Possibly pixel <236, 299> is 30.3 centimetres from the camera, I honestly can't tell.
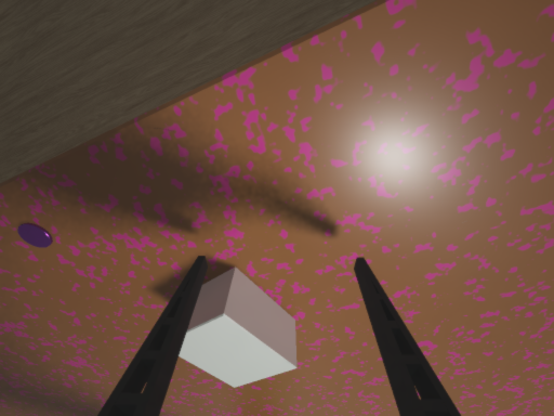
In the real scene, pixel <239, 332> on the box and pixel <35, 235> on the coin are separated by 15.6 centimetres, point to point.
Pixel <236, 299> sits 15.3 centimetres from the camera.
